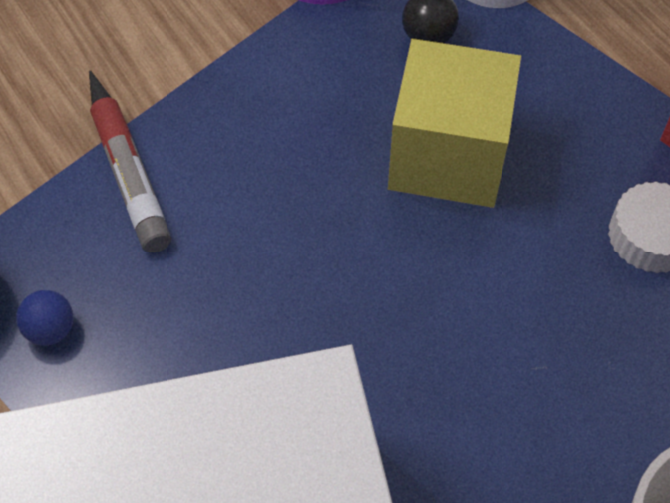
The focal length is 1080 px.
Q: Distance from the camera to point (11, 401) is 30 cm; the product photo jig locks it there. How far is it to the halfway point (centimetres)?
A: 15 cm
